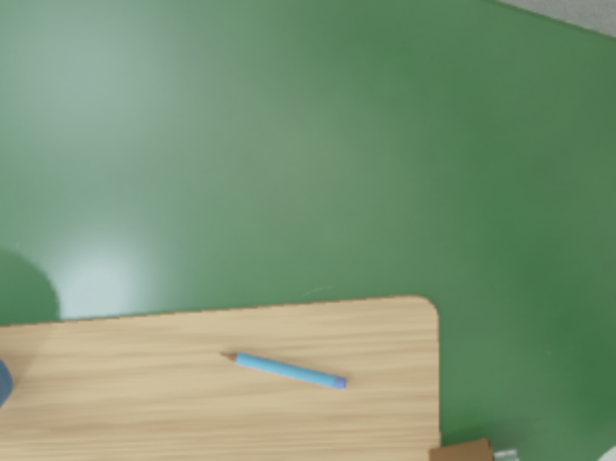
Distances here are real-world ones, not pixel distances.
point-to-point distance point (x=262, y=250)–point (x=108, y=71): 128 millimetres
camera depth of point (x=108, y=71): 319 millimetres
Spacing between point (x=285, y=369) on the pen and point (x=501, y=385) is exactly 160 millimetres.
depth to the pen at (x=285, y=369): 416 millimetres
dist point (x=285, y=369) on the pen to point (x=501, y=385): 160 millimetres
